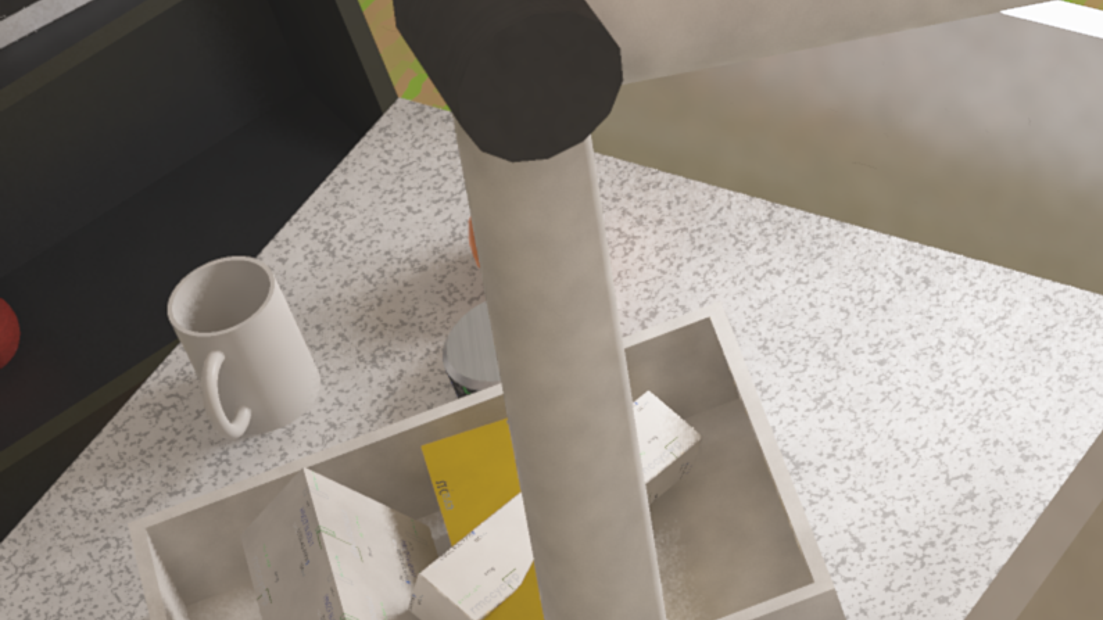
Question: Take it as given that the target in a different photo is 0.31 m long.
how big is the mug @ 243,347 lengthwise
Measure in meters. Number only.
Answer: 0.11

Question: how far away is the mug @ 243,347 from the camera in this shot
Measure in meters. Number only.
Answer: 2.71

